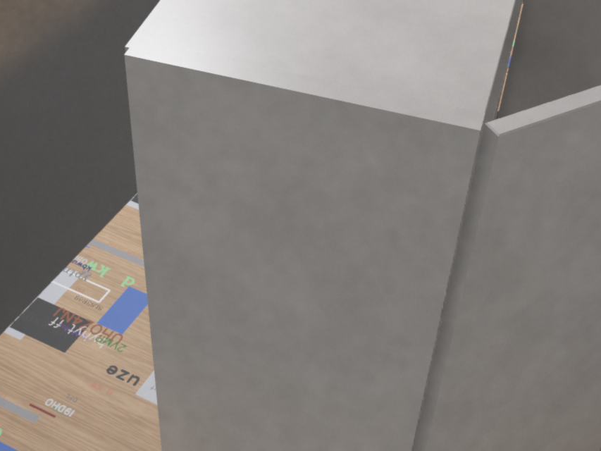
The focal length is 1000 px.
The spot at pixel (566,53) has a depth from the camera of 1022 mm.
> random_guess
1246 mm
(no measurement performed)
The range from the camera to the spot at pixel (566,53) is 1022 mm.
